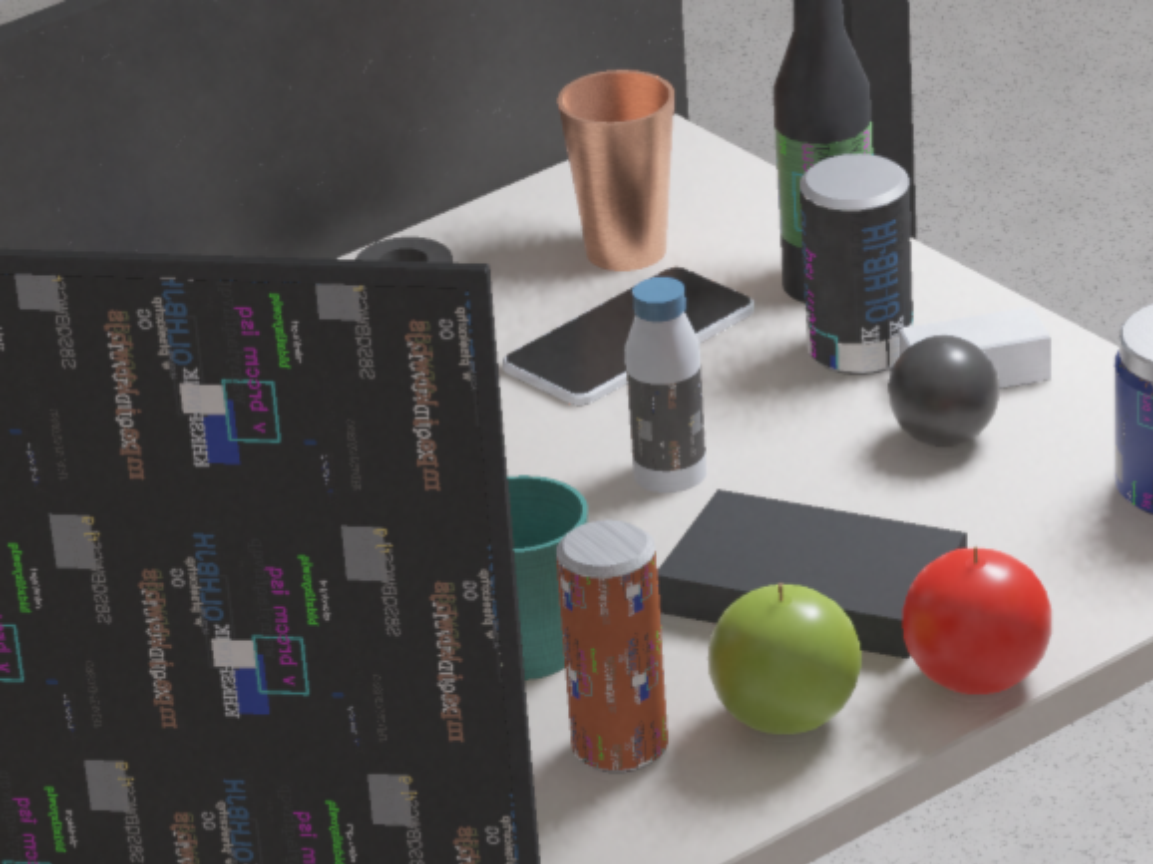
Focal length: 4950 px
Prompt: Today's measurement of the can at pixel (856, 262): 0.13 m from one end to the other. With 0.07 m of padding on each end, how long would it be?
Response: 0.27 m.

